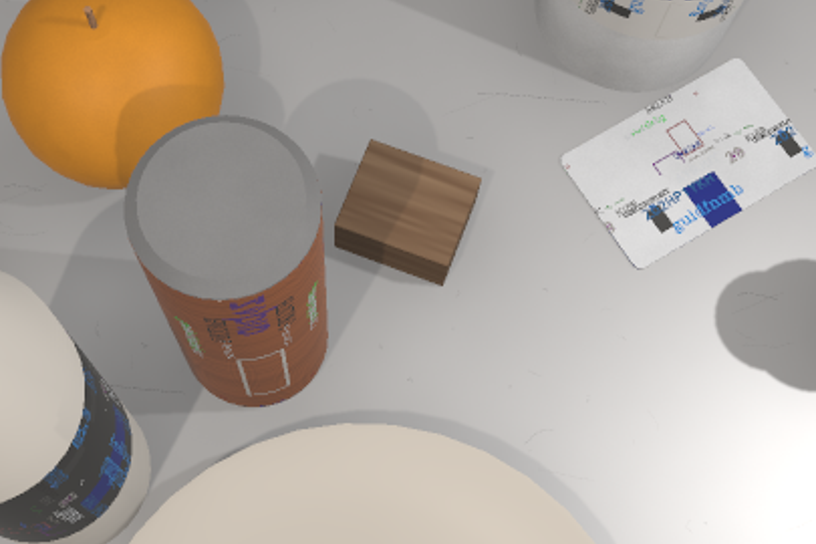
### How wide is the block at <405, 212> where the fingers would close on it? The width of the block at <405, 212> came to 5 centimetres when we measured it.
5 centimetres.

